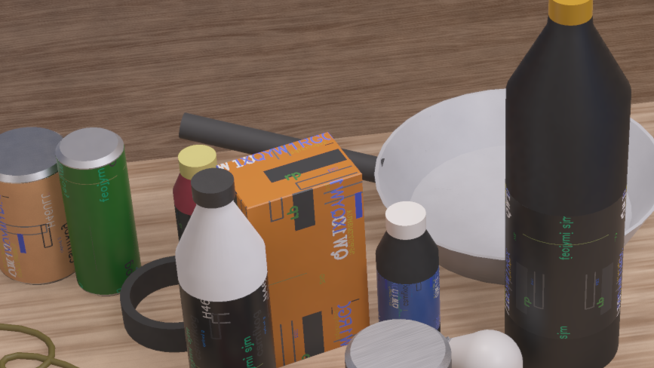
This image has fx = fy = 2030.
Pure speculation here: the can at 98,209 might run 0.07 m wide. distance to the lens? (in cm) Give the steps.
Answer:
True span ≈ 5.2 cm
Endpoints: (66, 217), (132, 206)
Span in the image = √((132 − 66)² + (217 − 206)²) = 67 px
Depth = focal length × true span / span in the image = 2030 × 5.2 / 67 = 157.6 cm
